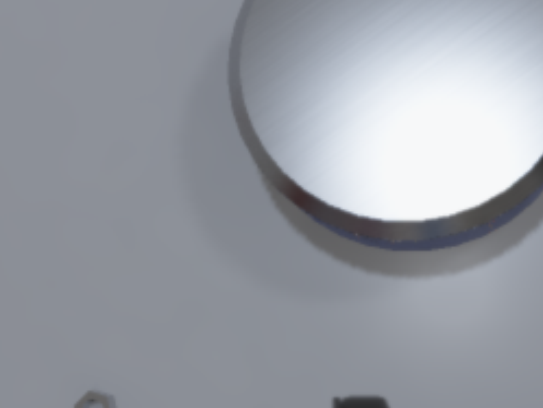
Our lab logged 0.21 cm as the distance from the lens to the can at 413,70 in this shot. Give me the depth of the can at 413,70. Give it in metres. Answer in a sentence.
0.21 cm can't be right. It looks like about 0.207 meters.
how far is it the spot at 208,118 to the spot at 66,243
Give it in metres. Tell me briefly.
Around 0.053 meters, point to point.
